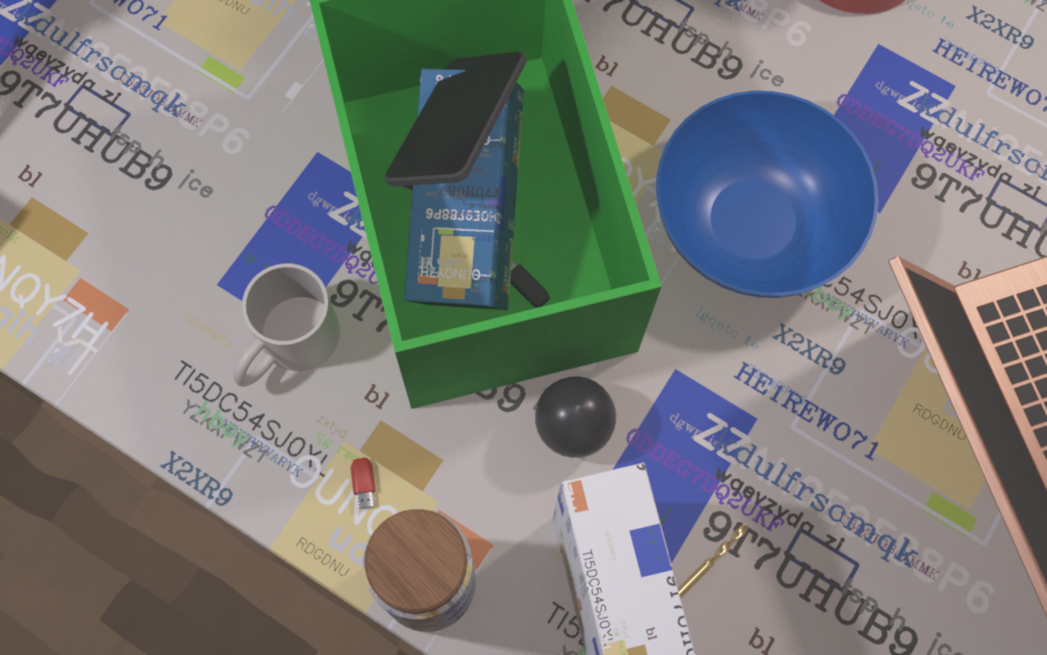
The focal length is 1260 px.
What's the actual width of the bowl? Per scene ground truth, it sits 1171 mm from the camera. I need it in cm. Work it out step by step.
Depth = 117.1 cm (from the question)
Edges: (656, 194), (877, 194)
Span in the image = 877 - 656 = 221 px
True span = depth * span in the image / focal length = 117.1 * 221 / 1260 = 20.5 cm
